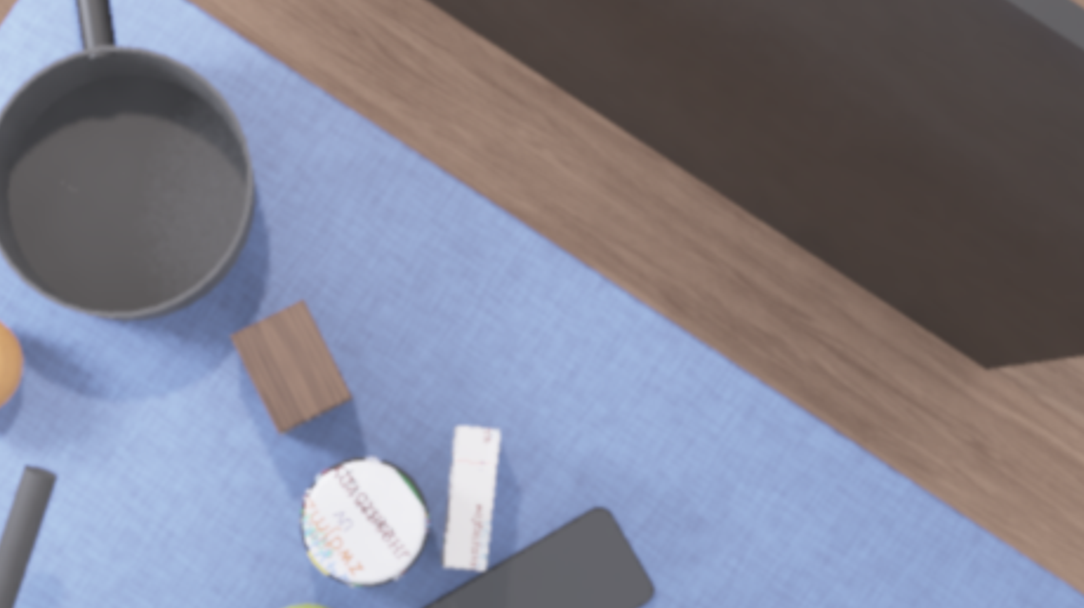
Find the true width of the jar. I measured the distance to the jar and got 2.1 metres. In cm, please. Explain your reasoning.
Depth ≈ 210.0 cm (from the question)
Endpoints: (300, 521), (427, 521)
Size in the image = 427 − 300 = 127 px
Focal length ≈ 2640 px
Actual size = depth × size in the image ÷ focal length = 210.0 × 127 ÷ 2640 = 10.1 cm
